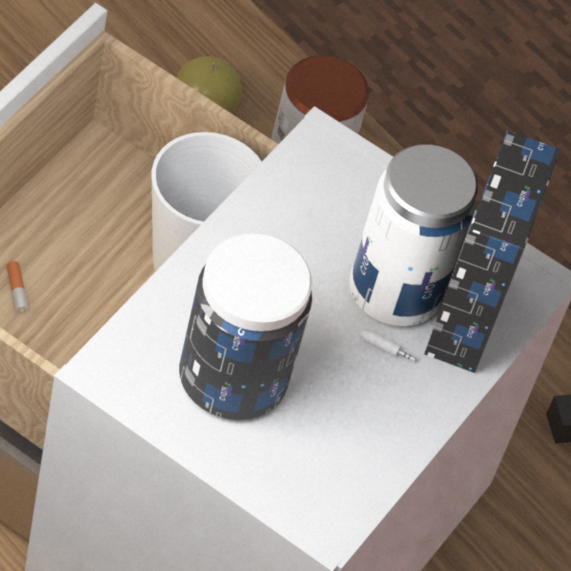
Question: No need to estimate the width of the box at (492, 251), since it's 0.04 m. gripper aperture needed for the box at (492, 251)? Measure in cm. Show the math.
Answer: Real size ≈ 4.0 cm (from the question)
No estimate is needed, so the answer is 4.0 cm.
